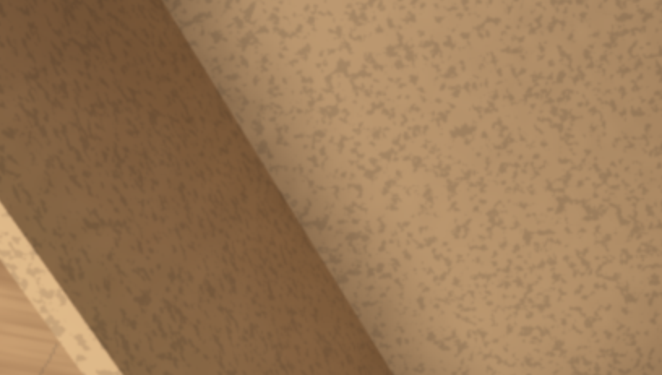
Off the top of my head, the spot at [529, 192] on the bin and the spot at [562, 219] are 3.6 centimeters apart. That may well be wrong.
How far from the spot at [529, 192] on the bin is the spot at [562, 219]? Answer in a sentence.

Measured point to point, the spot at [529, 192] on the bin and the spot at [562, 219] are 0.8 centimeters apart.

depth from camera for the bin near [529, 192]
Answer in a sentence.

The distance between the lens and the bin near [529, 192] is 19.5 centimeters.

